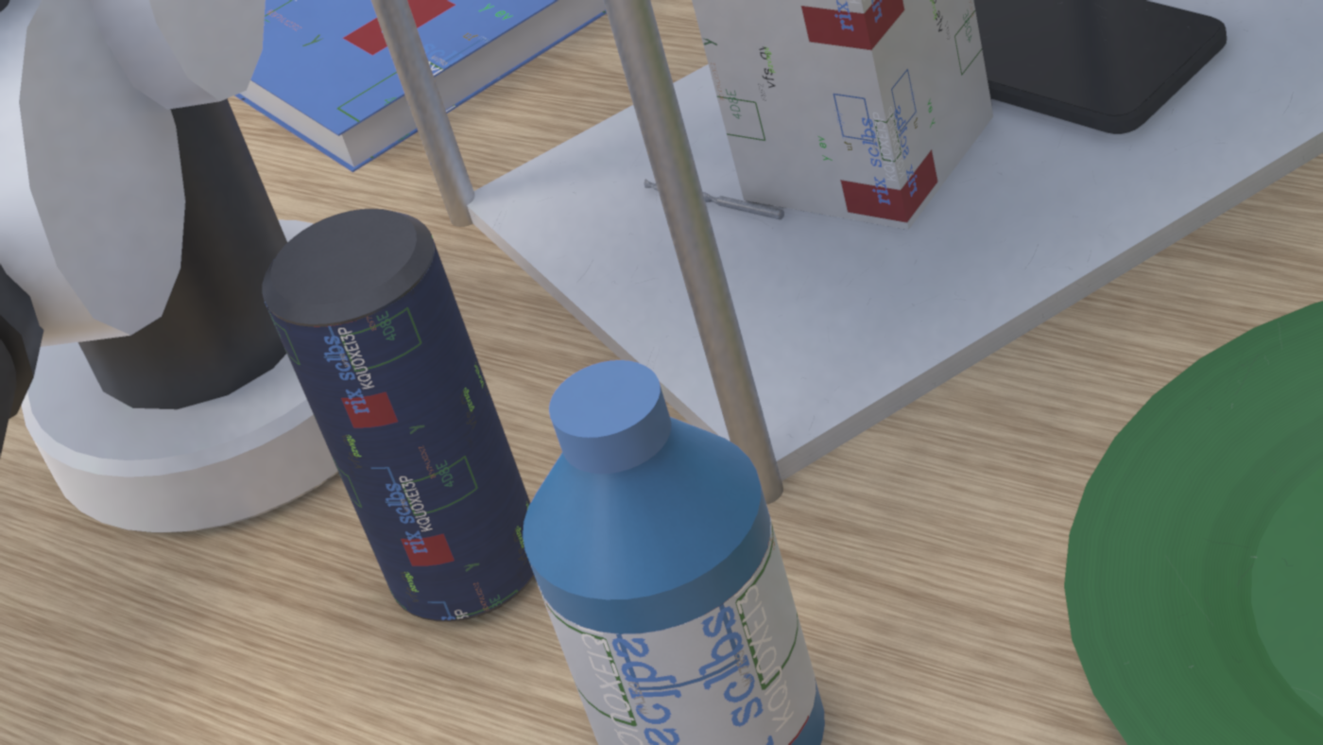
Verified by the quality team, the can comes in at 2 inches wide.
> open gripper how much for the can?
2 inches
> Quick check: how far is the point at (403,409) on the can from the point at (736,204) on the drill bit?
8 inches
